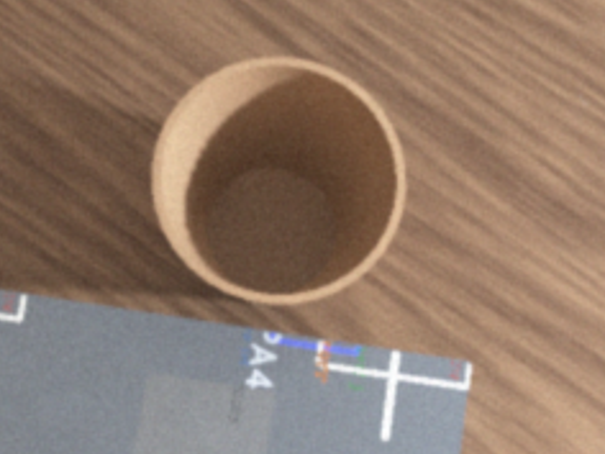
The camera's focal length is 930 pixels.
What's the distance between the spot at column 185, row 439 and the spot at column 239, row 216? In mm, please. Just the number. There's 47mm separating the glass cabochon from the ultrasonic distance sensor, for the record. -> 96
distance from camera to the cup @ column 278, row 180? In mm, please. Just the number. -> 397
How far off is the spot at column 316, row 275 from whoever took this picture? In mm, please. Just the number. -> 389
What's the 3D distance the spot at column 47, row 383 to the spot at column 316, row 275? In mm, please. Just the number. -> 117
